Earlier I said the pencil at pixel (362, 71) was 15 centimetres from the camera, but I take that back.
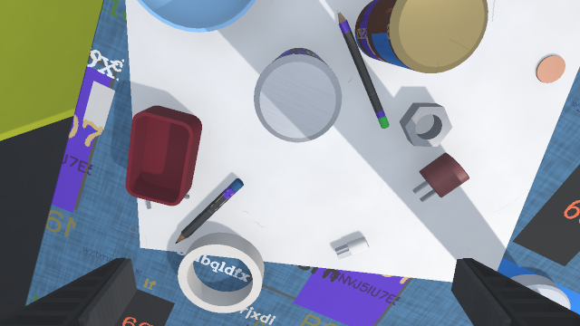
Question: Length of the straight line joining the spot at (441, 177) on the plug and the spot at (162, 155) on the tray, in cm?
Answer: about 28.2 centimetres

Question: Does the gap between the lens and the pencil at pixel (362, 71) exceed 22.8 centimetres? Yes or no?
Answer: yes

